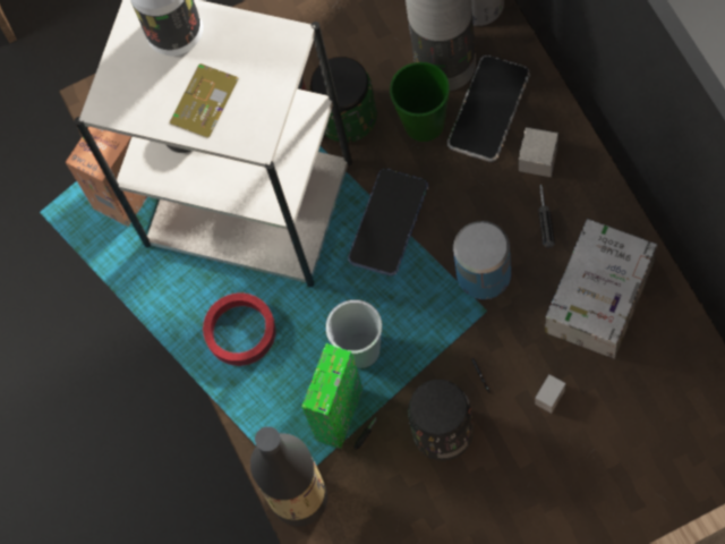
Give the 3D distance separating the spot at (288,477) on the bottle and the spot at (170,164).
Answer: In the real scene, the spot at (288,477) on the bottle and the spot at (170,164) are separated by 0.45 metres, point to point.
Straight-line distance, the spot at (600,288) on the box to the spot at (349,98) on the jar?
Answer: The 3D distance between the spot at (600,288) on the box and the spot at (349,98) on the jar comes to 0.43 metres.
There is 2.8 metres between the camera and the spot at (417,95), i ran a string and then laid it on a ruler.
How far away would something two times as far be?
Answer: That would be 5.6 metres.
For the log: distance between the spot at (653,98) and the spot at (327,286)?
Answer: As the crow flies, the spot at (653,98) to the spot at (327,286) is 0.57 metres.
